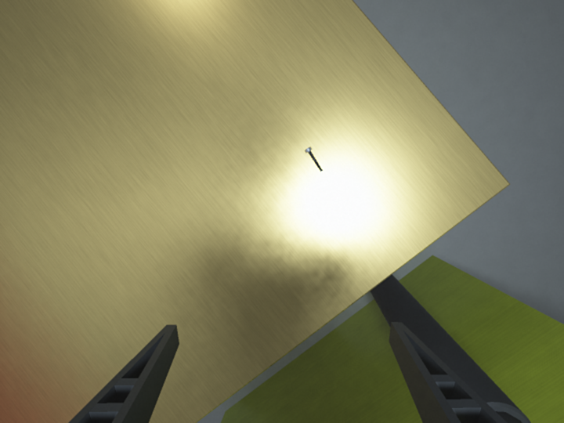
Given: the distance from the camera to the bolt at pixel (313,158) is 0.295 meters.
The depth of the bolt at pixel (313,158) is 0.295 meters.
